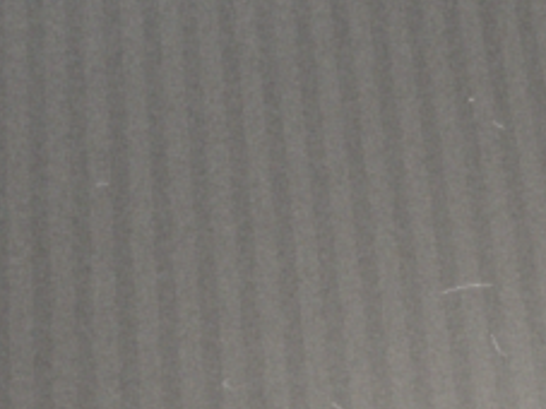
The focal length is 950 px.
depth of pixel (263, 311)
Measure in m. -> 0.323
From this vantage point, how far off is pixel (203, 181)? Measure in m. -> 0.329
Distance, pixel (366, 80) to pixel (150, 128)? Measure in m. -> 0.08
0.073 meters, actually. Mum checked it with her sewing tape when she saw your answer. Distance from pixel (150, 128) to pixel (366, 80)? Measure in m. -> 0.073
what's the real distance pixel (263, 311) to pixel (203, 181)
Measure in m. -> 0.044
